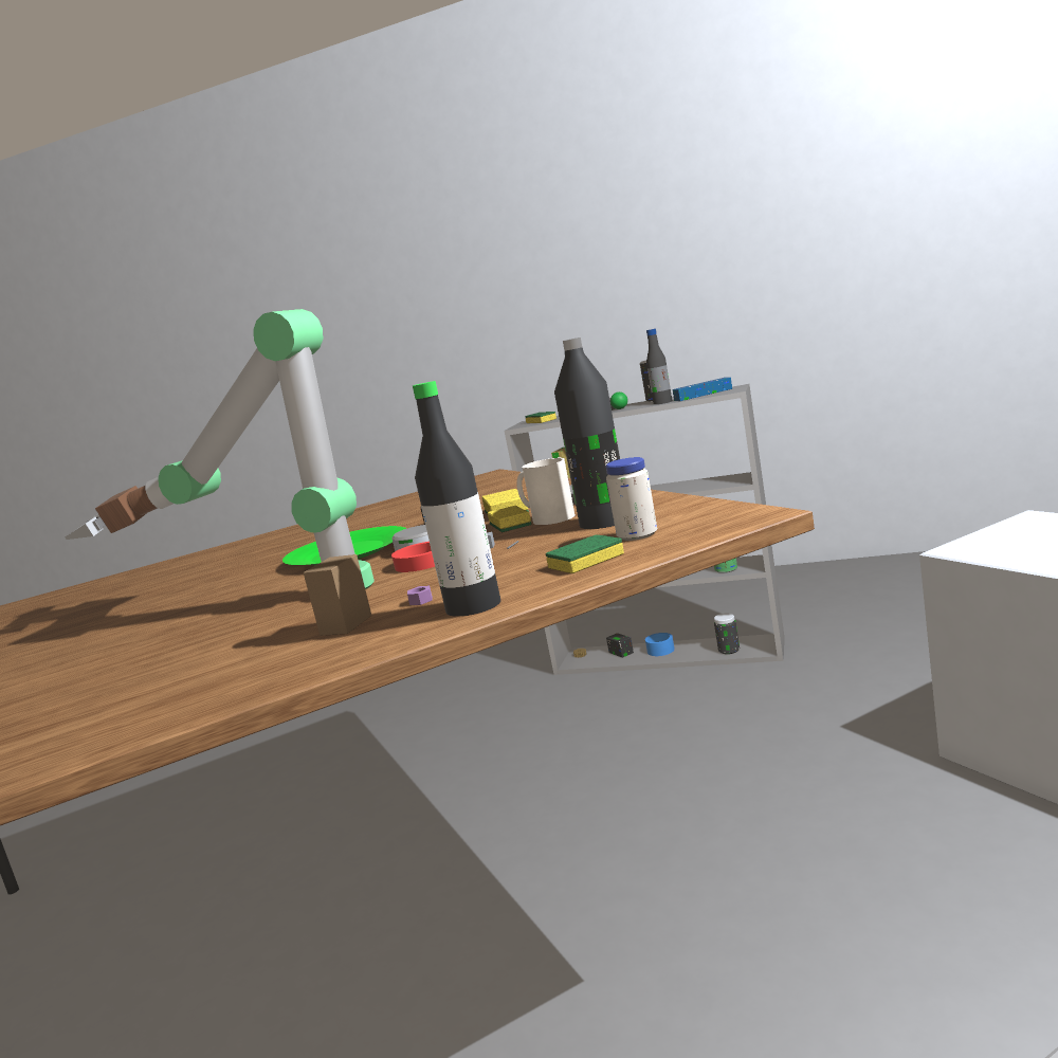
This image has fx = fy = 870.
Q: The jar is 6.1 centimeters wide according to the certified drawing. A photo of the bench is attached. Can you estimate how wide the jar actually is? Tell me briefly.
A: The answer is 6.1 centimeters.
